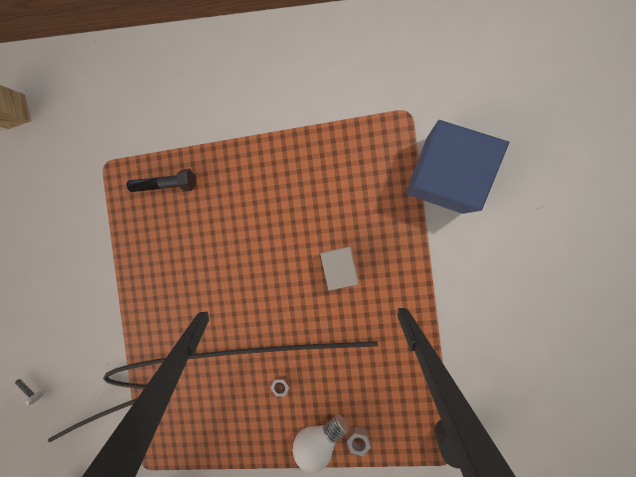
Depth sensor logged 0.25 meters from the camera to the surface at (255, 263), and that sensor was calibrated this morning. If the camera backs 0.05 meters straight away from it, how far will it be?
It works out to 0.3 meters.
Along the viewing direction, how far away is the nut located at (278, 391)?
That's 0.247 meters.
